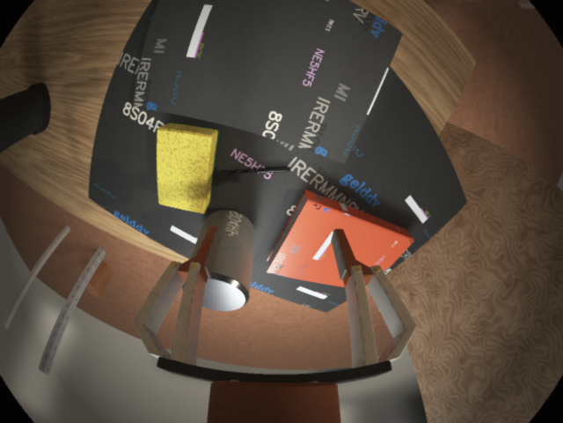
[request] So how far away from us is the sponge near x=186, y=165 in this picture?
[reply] 18.8cm
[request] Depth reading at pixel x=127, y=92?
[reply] 15.9cm
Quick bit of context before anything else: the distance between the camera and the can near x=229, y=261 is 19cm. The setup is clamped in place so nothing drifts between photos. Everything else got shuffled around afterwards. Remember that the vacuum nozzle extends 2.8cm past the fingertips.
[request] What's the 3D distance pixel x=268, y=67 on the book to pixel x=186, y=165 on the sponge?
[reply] 12.4cm
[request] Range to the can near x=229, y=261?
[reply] 19cm
